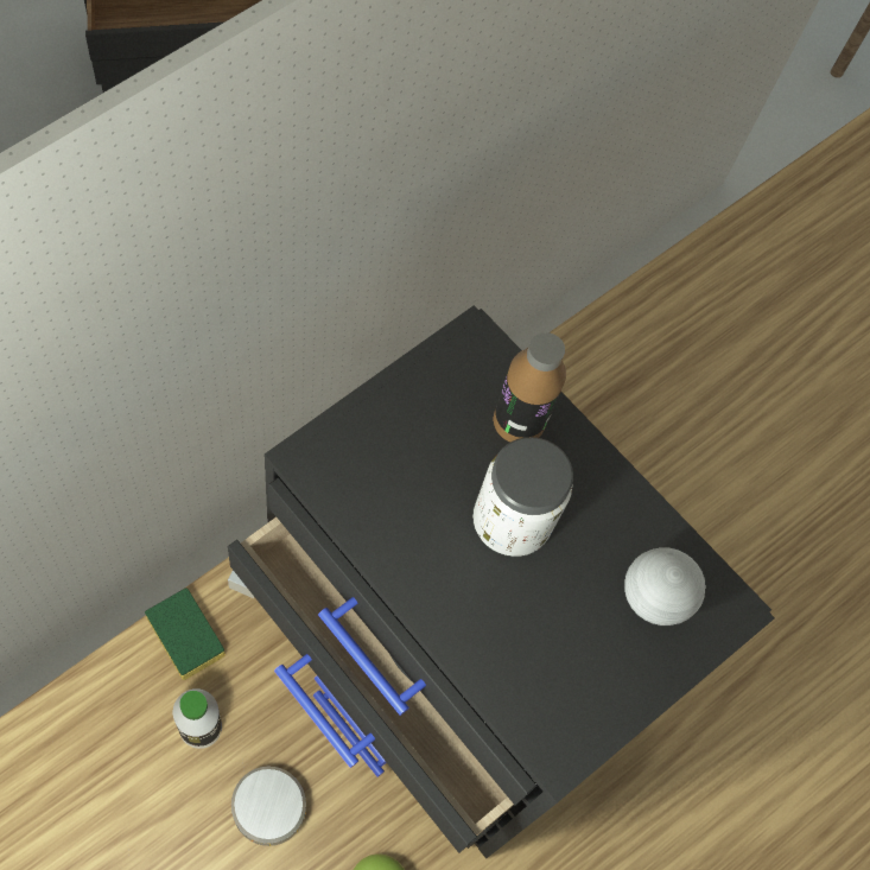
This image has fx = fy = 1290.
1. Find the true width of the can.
The can: about 0.083 metres.
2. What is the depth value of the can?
The camera is 1.452 metres from the can.
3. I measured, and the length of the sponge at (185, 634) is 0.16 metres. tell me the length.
0.16 metres.
